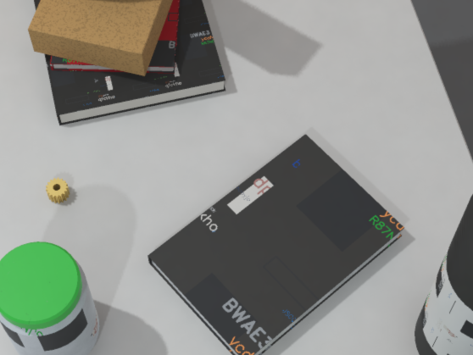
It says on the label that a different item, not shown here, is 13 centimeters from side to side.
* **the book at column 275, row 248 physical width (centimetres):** 14
